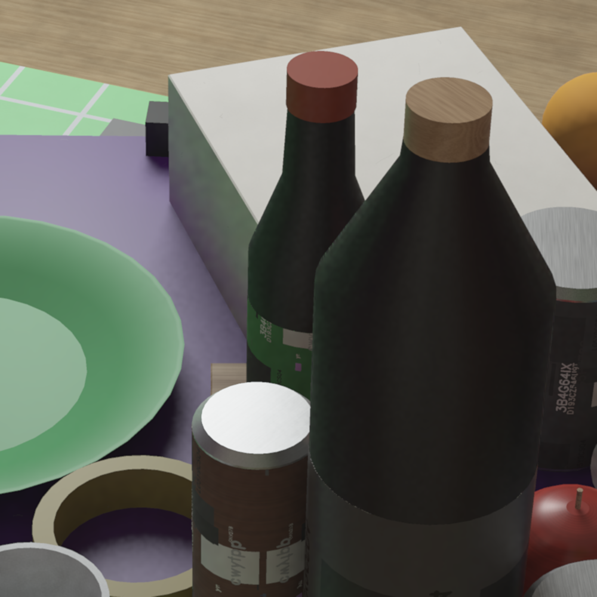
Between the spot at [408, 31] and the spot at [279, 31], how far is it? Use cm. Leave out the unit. 14.9
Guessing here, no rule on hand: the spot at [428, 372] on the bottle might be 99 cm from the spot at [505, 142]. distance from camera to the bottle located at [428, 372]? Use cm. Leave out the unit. 79.8
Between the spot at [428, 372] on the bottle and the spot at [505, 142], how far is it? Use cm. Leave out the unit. 40.4
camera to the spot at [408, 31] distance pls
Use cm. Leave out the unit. 263.9
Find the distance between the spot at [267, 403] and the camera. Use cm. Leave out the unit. 92.7
